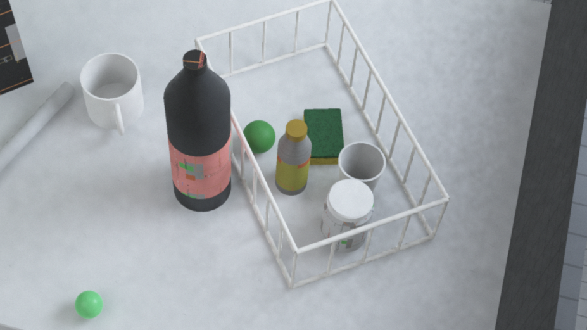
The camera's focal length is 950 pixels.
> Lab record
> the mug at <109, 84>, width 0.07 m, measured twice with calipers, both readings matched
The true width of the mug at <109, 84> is 0.07 m.
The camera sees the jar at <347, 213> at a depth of 1.03 m.
